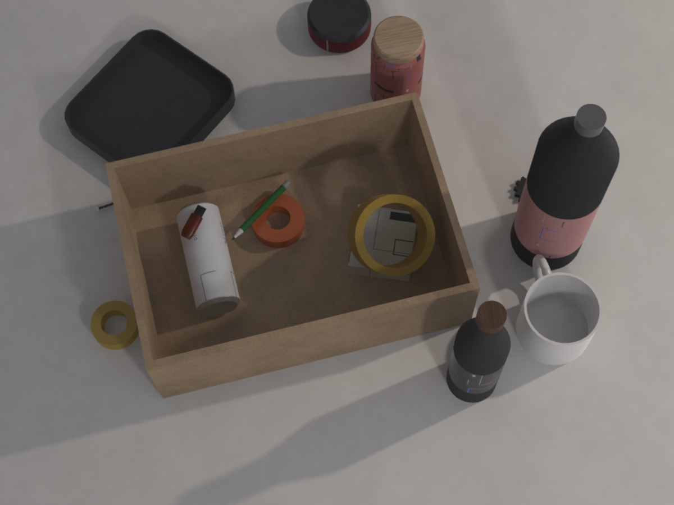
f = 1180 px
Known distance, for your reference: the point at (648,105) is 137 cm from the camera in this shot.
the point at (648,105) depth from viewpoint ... 137 cm
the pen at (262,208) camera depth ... 129 cm
